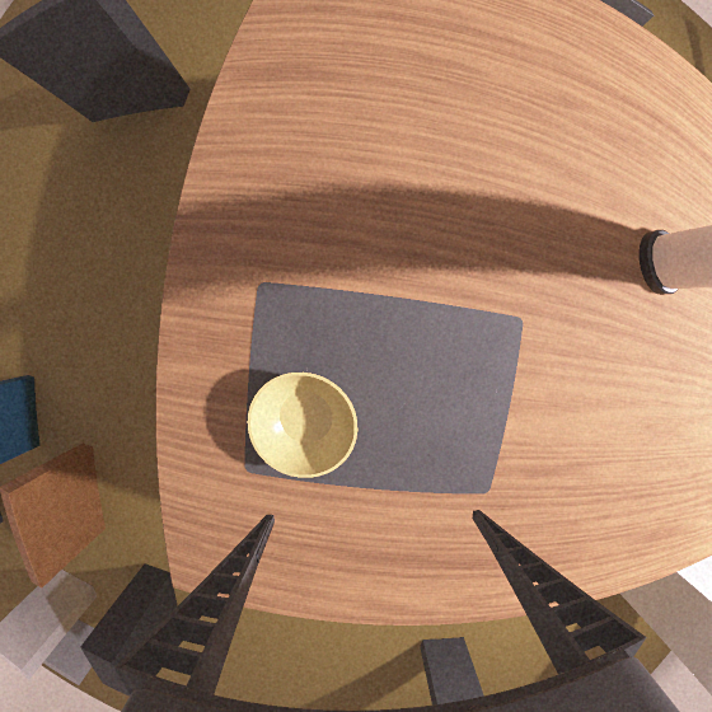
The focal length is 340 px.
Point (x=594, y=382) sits 349 millimeters from the camera.
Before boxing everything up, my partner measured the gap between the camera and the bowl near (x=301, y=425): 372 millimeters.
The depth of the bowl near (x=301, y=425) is 372 millimeters.
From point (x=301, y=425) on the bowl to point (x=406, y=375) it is 128 millimeters.
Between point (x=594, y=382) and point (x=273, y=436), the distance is 412 millimeters.
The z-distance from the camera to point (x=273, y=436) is 363 millimeters.
